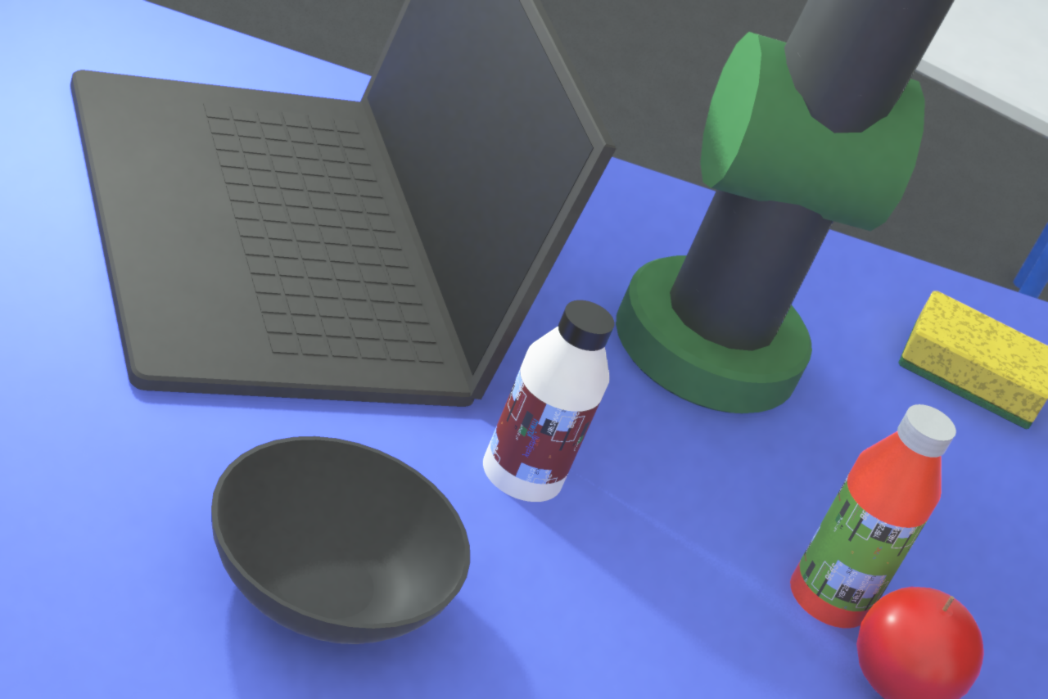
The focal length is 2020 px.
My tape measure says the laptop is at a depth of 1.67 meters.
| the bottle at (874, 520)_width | 0.062 meters. |
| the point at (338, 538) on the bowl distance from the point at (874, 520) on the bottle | 0.376 meters. |
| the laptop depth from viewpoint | 1.67 meters. |
